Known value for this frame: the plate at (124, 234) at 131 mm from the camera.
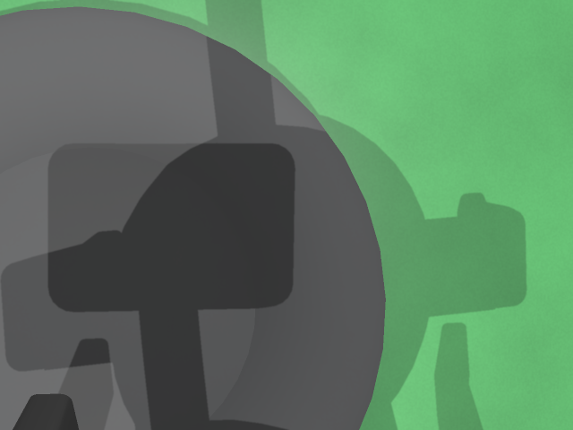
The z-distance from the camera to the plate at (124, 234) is 131 mm.
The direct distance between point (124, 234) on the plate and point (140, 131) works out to 21 mm.
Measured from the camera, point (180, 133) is 129 mm away.
